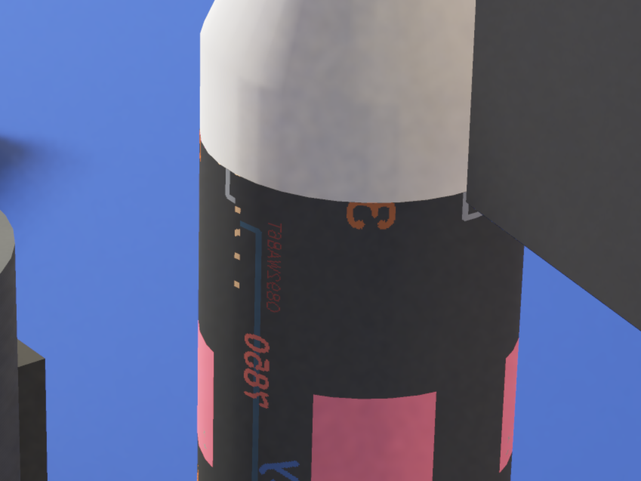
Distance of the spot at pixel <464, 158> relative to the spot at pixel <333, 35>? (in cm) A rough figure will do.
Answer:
About 3 centimeters, straight-line.
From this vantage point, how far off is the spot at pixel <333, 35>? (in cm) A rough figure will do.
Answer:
Looks like 51 centimeters.
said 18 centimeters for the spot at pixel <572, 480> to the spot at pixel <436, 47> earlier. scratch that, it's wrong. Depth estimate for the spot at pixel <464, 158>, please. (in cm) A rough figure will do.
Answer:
About 52 centimeters from the camera.
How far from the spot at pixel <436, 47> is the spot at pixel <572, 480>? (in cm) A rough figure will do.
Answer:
Roughly 17 centimeters in a straight line.
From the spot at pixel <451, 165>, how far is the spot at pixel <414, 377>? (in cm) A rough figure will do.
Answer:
Approximately 4 centimeters.
